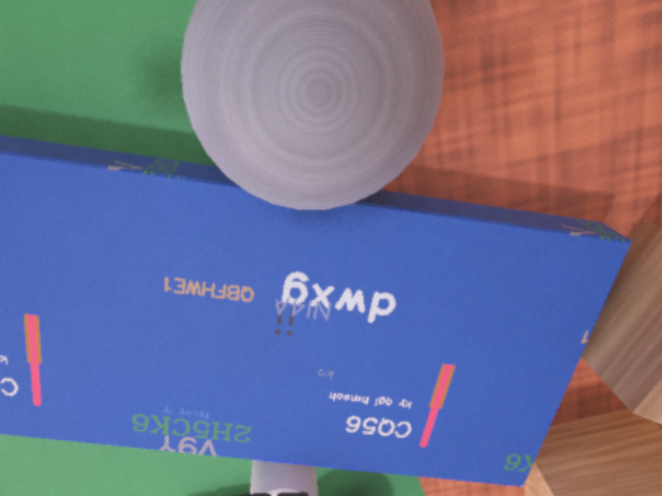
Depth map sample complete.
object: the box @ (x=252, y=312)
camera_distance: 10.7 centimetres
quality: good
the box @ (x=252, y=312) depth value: 10.7 centimetres.
